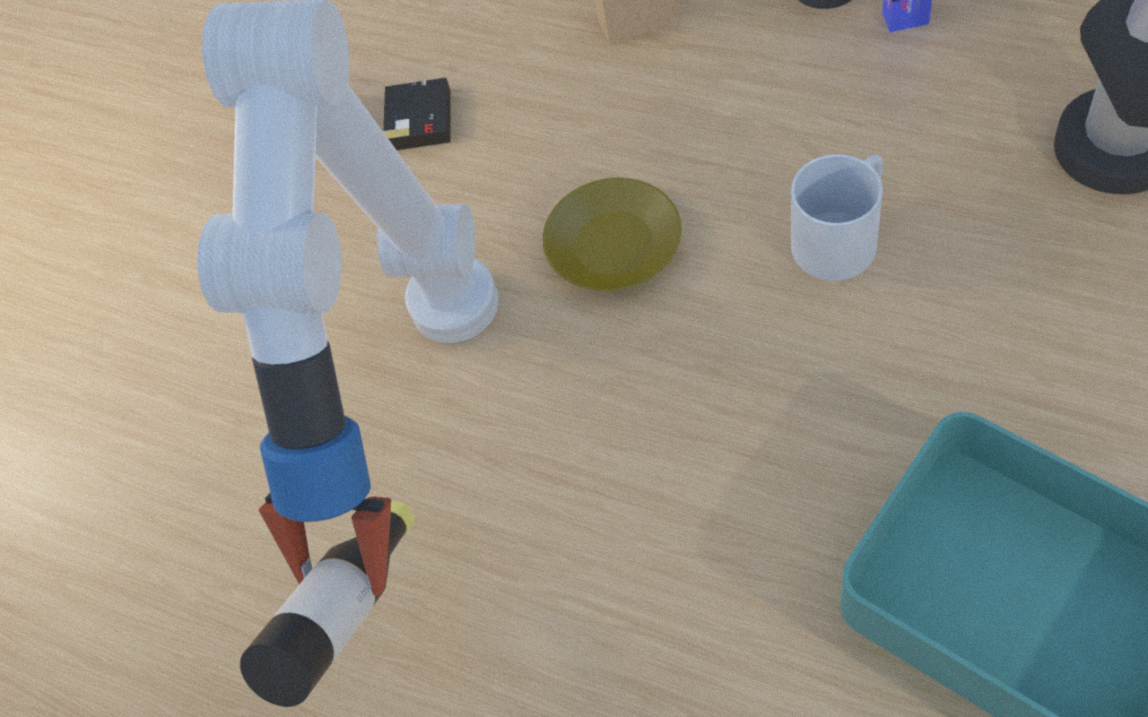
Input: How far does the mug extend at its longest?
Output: about 13 cm
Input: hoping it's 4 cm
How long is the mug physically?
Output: about 13 cm
